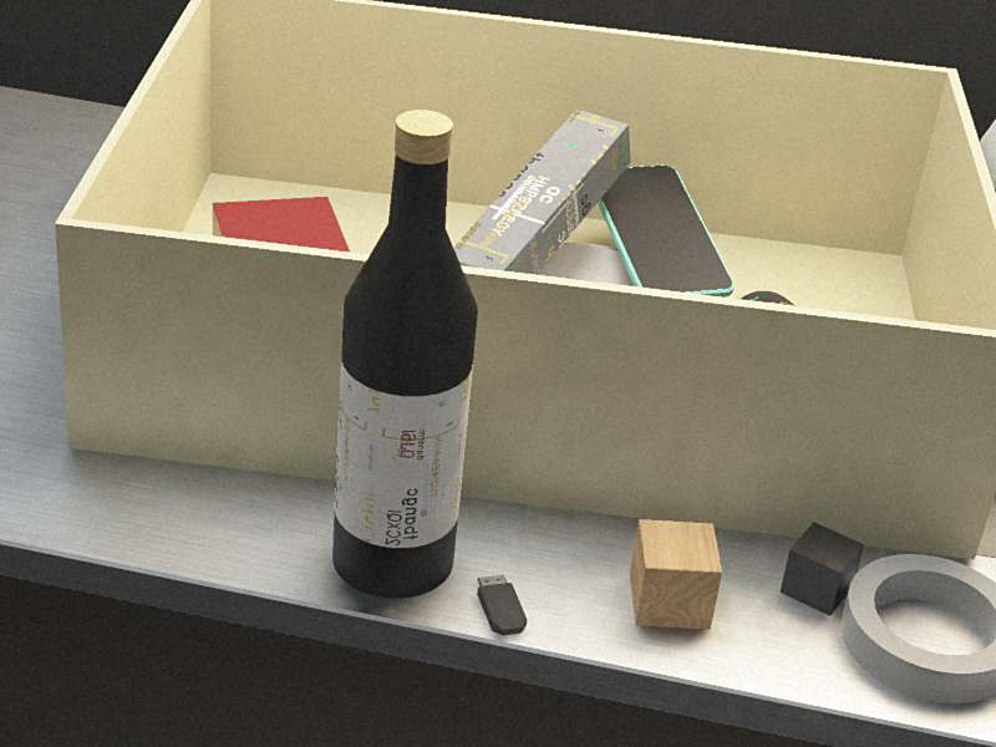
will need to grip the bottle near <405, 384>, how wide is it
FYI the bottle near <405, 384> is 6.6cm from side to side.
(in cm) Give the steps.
Actual size ≈ 6.6 cm (given)
Answer: 6.6 cm
